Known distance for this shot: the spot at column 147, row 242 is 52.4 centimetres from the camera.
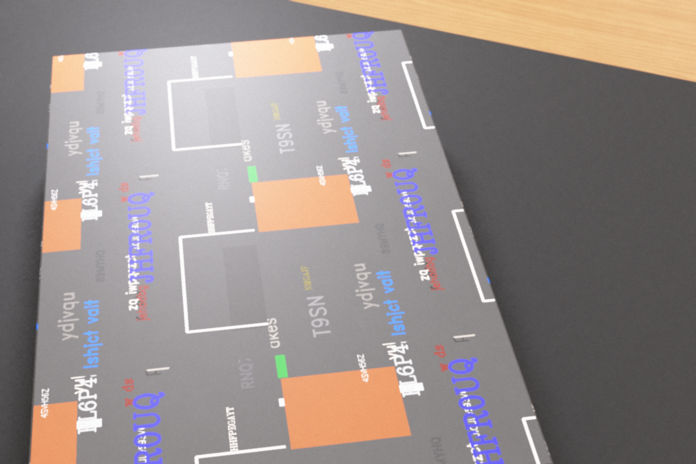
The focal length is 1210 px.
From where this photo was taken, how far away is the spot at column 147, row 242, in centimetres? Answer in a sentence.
Measured from the camera, the spot at column 147, row 242 is 52.4 cm away.

